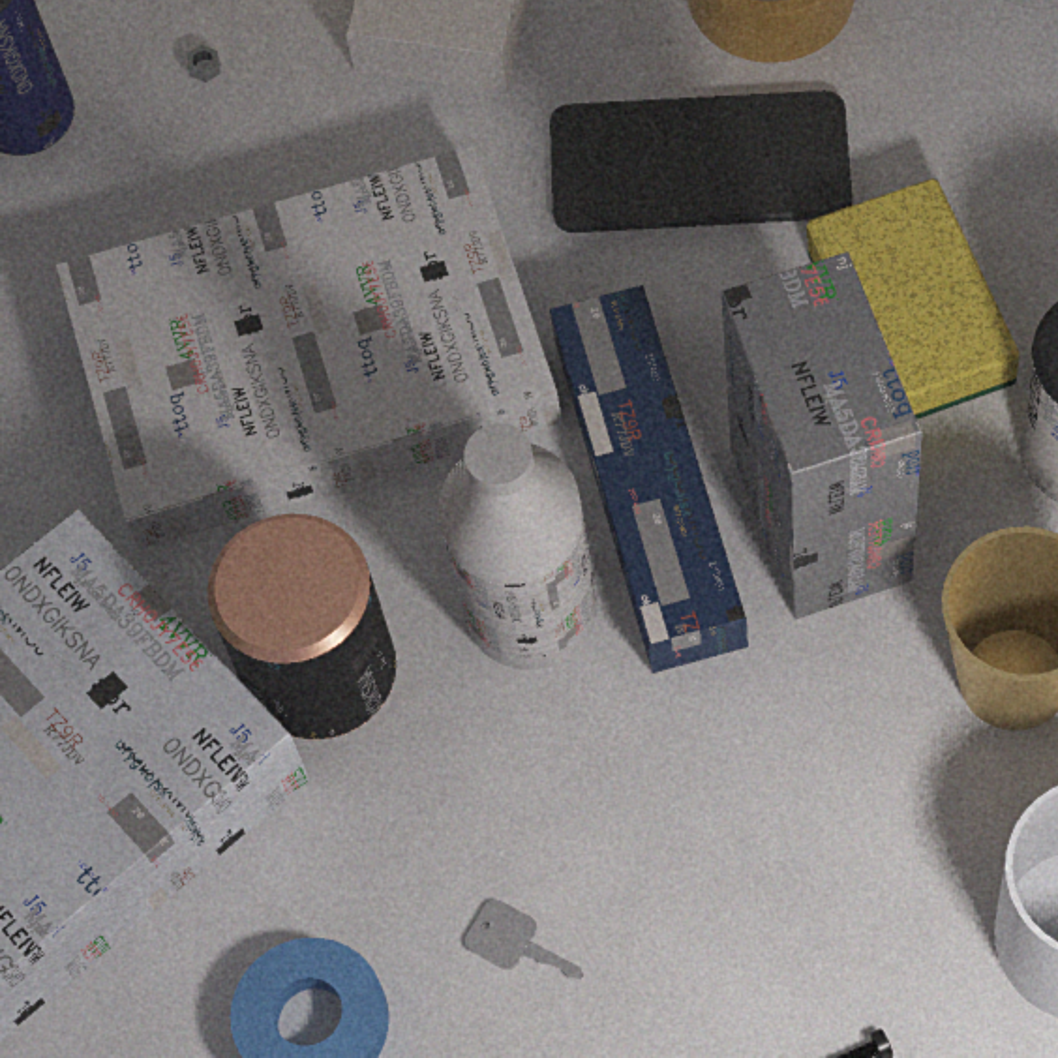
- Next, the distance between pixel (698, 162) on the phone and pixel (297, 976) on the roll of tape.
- 0.48 meters.
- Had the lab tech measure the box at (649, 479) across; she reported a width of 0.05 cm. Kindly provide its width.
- 0.05 cm can't be right. It looks like about 0.05 meters.
